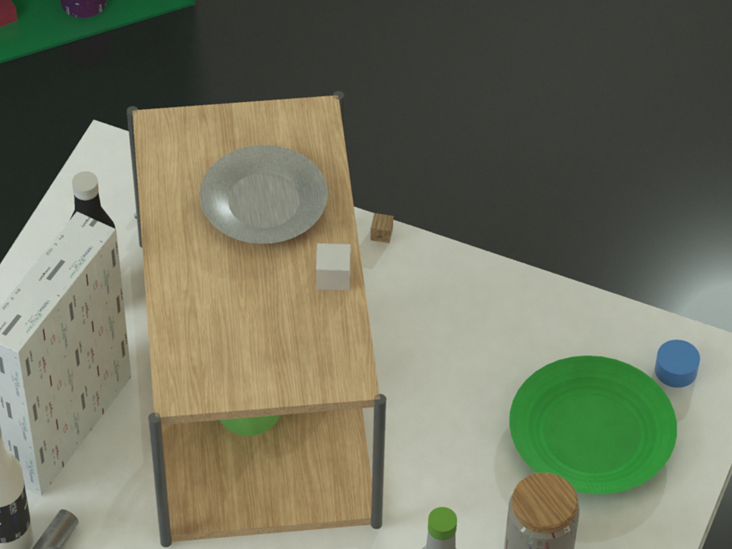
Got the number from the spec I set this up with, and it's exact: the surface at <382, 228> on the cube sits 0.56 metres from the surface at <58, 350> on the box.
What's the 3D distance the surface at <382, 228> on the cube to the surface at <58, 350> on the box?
0.56 metres
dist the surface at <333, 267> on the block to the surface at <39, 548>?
0.5 metres
